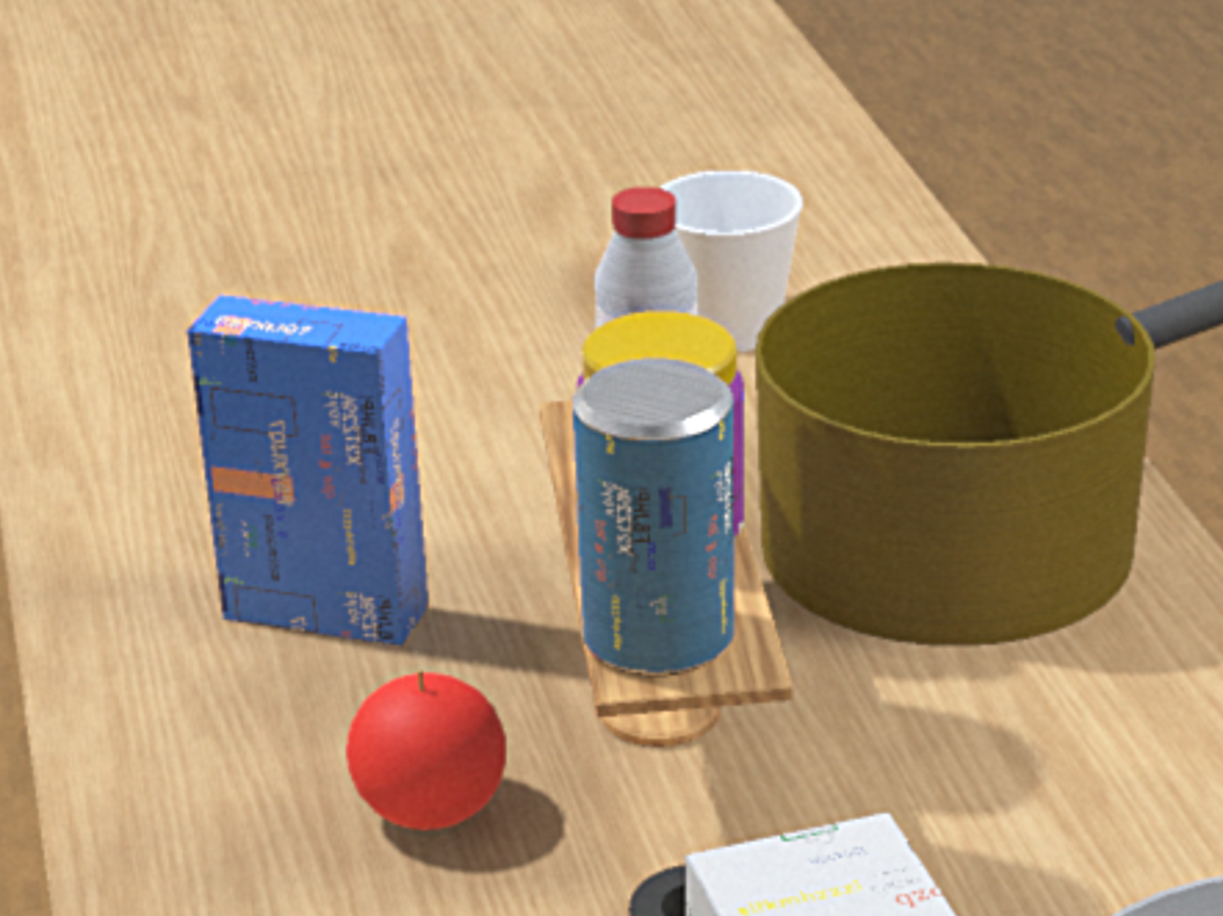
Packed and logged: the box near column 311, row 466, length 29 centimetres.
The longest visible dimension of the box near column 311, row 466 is 29 centimetres.
